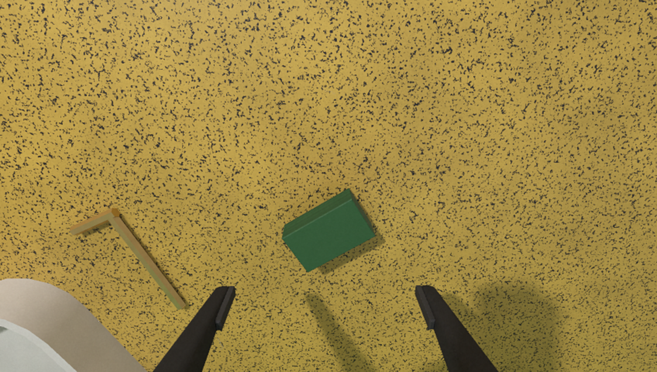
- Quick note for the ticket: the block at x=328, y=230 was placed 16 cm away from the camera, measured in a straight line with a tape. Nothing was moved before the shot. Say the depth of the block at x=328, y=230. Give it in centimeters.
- 16 centimeters
